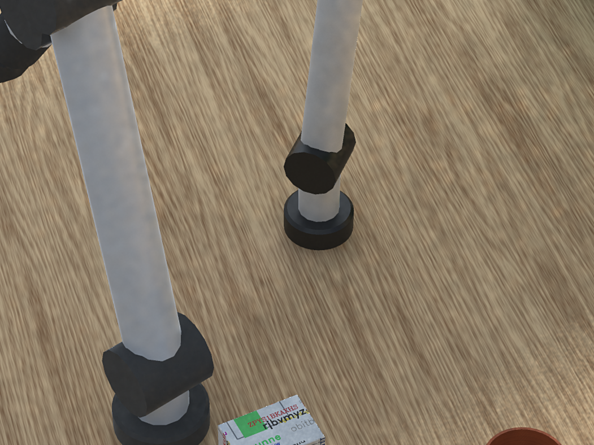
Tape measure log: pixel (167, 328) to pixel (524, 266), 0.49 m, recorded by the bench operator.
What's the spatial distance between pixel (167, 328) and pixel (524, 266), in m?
The direct distance between pixel (167, 328) and pixel (524, 266) works out to 0.49 m.
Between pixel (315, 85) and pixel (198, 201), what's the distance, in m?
The distance from pixel (315, 85) to pixel (198, 201) is 0.28 m.
